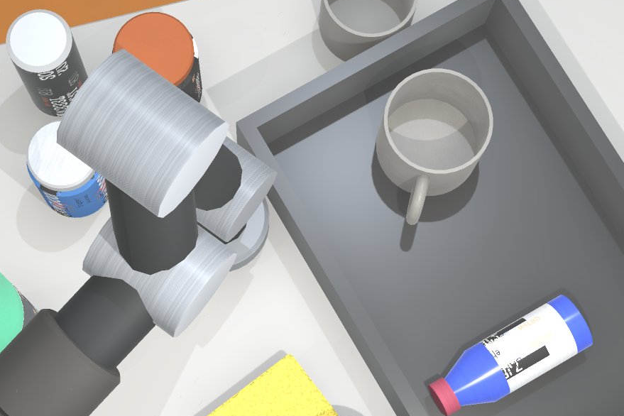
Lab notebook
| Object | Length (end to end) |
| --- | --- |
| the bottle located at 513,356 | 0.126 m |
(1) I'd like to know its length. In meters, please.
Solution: 0.126
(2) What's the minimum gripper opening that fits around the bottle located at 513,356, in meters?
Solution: 0.043
